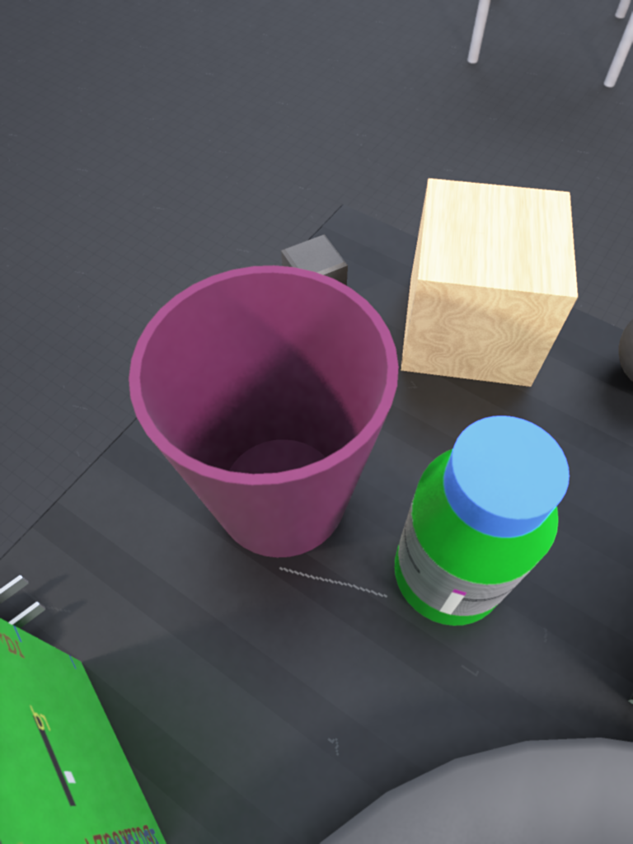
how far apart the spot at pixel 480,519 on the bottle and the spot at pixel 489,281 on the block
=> About 11 cm
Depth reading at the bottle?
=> About 15.9 cm
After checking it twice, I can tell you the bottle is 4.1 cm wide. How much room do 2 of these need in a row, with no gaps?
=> 8.2 cm
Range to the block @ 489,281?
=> About 23.5 cm
